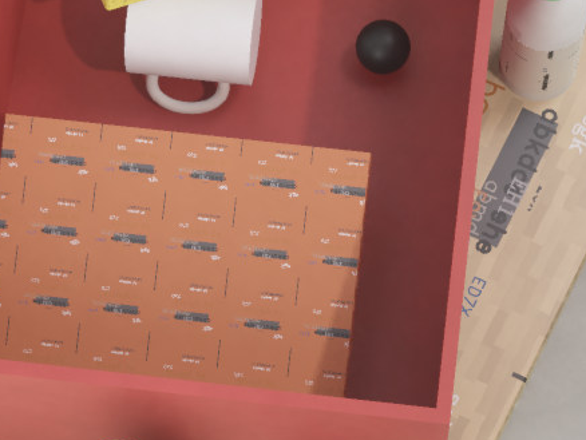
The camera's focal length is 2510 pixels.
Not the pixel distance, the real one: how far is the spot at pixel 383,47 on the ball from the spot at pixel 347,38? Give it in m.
0.06 m
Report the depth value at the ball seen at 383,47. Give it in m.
2.05 m
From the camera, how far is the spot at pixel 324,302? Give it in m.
1.94 m
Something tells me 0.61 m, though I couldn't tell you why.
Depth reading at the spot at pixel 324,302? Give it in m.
1.94 m
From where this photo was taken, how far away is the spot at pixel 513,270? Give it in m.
2.03 m
